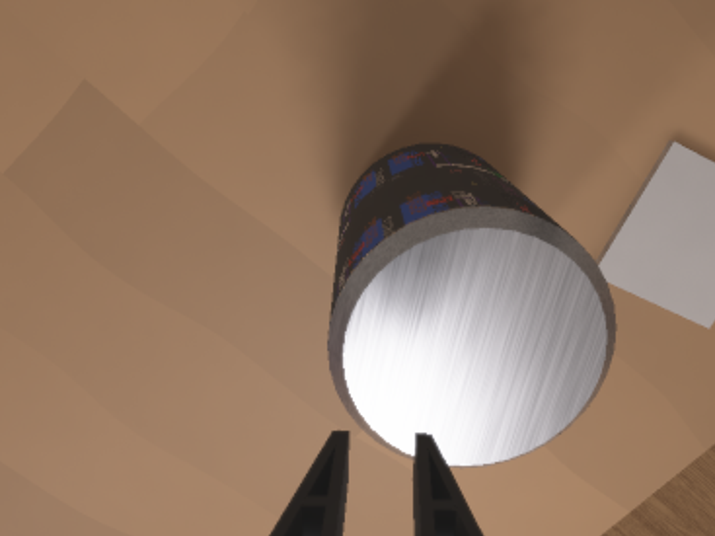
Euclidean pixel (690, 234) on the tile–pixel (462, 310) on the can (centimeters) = 15.7
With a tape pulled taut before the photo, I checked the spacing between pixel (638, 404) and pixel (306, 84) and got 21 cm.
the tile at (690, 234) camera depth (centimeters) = 24.7
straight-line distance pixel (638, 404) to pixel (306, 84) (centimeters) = 21
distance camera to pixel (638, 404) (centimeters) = 28.1
